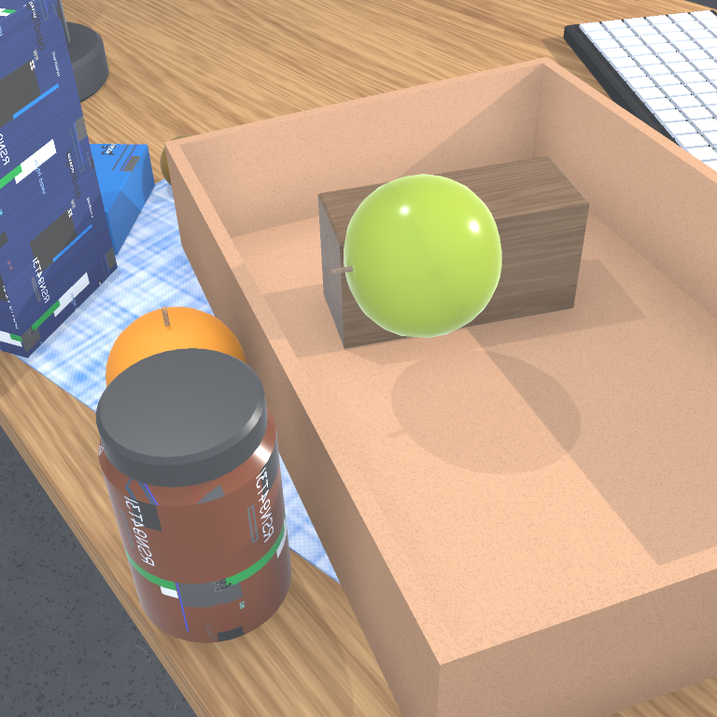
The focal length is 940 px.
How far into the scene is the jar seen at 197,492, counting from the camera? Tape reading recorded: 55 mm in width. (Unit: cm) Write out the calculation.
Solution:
Physical span ≈ 5.5 cm (as stated)
Edges: (115, 519), (280, 471)
Apparent span = √((280 - 115)² + (519 - 471)²) = 172 px
Distance = focal length · physical span / apparent span = 940 · 5.5 / 172 = 30.1 cm
